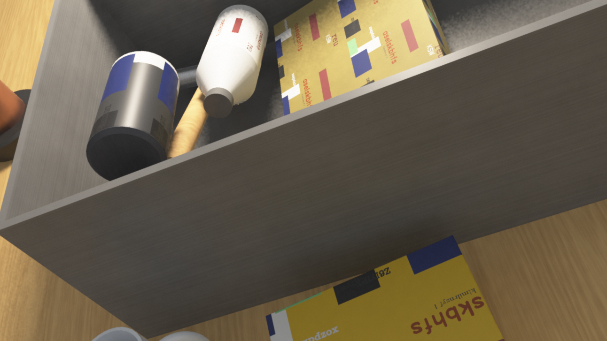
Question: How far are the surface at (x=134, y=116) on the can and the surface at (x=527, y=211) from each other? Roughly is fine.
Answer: 35 cm

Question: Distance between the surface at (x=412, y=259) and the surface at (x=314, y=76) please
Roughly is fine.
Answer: 27 cm

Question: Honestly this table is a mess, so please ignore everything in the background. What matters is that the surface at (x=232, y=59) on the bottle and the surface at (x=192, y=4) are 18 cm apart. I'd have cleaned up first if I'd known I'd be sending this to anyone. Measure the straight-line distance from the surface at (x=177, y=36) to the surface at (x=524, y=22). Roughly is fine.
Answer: 44 cm

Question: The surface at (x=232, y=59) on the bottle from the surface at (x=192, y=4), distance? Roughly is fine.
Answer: 18 cm

